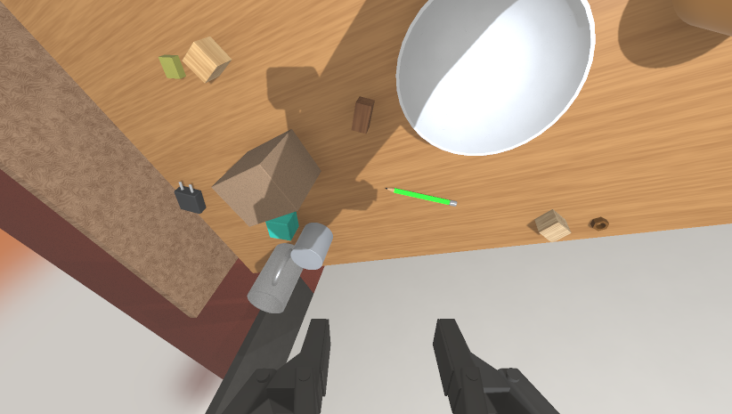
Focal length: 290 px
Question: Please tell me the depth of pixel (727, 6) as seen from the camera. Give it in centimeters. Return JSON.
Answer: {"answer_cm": 19.7}

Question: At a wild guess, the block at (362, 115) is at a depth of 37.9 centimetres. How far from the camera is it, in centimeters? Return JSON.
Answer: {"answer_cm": 34.5}

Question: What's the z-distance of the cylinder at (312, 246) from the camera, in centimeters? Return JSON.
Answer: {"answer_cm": 47.3}

